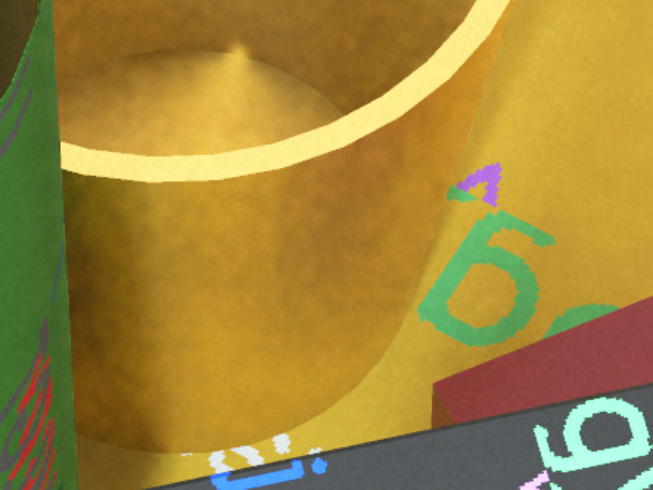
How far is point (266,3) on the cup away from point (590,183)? 4.2 centimeters
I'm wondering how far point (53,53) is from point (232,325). 10.4 centimeters
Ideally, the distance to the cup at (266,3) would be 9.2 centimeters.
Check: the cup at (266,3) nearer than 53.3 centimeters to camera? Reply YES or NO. NO
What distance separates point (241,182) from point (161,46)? 9.3 centimeters
